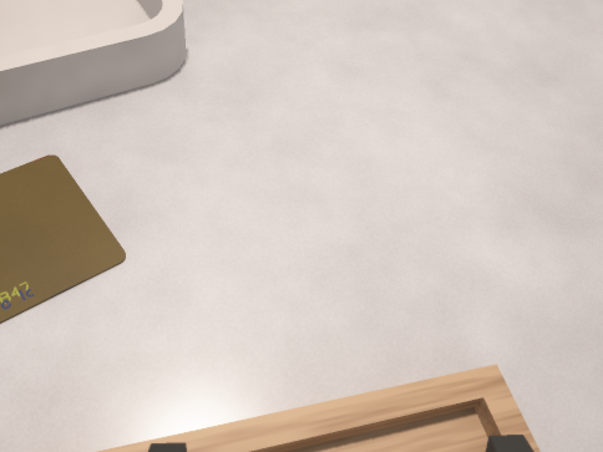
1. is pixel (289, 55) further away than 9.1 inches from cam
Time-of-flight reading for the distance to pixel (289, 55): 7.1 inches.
No
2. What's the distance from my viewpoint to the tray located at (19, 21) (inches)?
6.8 inches
